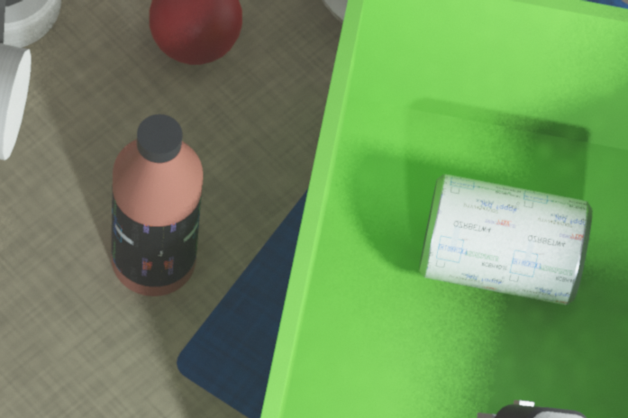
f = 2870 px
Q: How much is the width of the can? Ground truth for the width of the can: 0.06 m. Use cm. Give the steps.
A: Real size = 6.0 cm (your figure)
Answer: 6.0 cm
